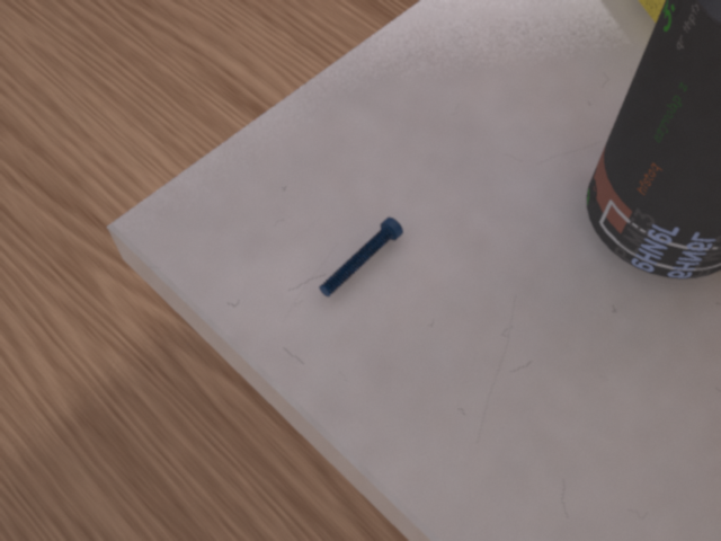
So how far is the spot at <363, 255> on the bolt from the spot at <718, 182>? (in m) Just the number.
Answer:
0.13
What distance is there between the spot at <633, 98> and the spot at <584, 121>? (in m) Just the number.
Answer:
0.086
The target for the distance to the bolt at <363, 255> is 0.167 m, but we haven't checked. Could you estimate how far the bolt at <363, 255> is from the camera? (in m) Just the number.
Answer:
0.306
